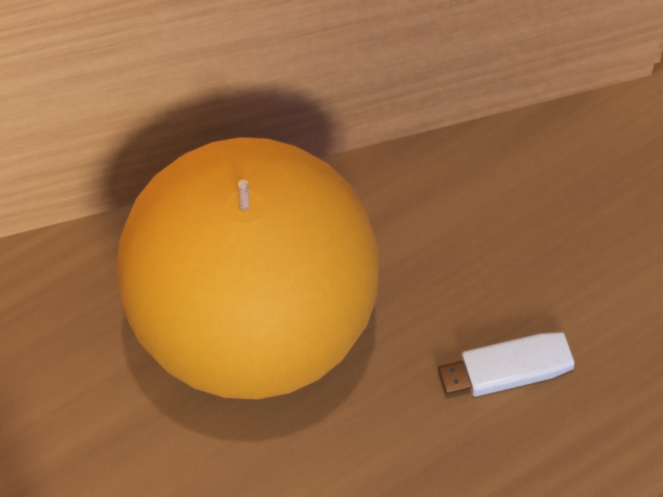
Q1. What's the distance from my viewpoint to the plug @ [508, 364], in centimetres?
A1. approx. 53.8 centimetres

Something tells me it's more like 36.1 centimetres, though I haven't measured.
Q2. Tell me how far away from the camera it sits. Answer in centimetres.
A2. approx. 53.8 centimetres

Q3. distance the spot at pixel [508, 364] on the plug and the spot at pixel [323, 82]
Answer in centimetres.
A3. approx. 8.9 centimetres

